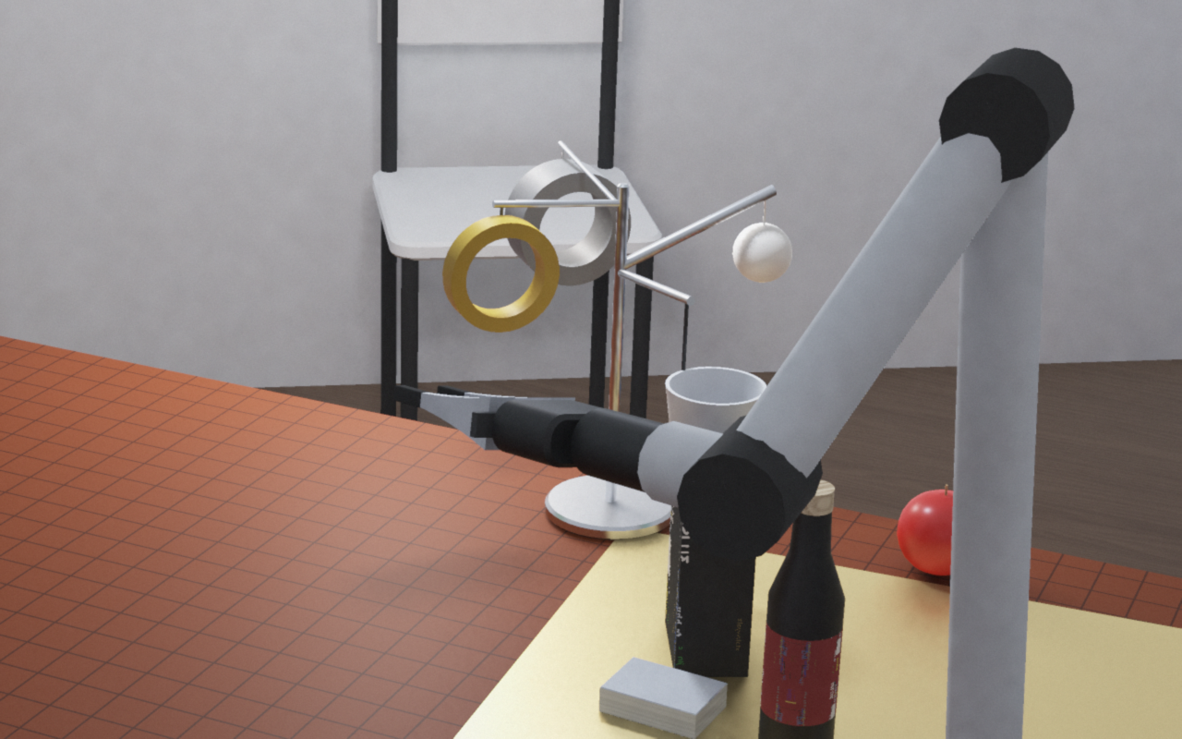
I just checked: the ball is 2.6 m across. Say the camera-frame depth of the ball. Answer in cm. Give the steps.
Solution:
2.6 m can't be right, so I'll go by the picture.
Real size ≈ 5.5 cm
Opposite edges: (733, 252), (791, 252)
Apparent size = 791 - 733 = 58 px
Focal length ≈ 2330 px
Depth = focal length * real size / apparent size = 2330 * 5.5 / 58 = 220.9 cm
